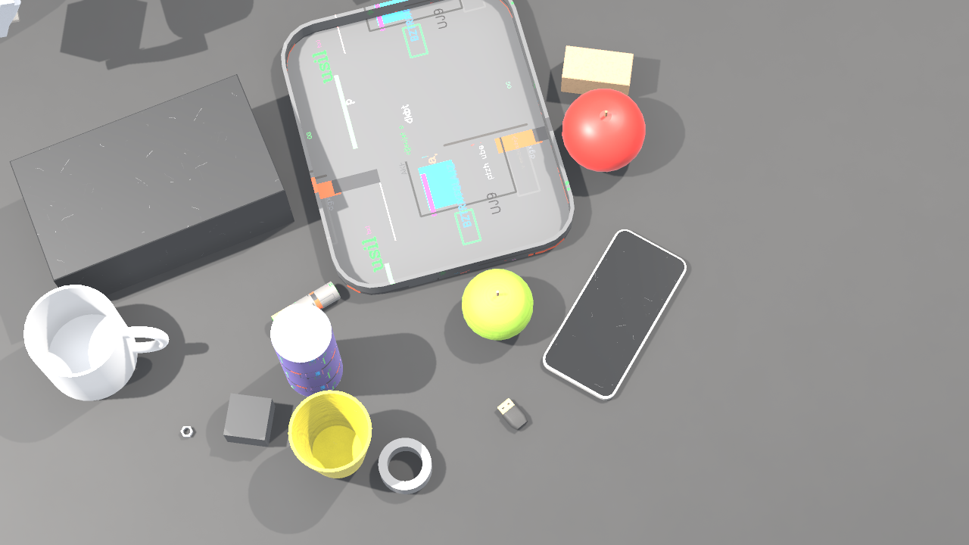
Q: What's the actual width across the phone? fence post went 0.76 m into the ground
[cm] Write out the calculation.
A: Distance from the camera: about 180.6 cm
Edges: (579, 294), (649, 334)
Span in the image = sqrt((649 - 579)^2 + (334 - 294)^2) = 81 px
Focal length: about 1940 px
Actual span = distance from the camera * span in the image / focal length = 180.6 * 81 / 1940 = 7.5 cm
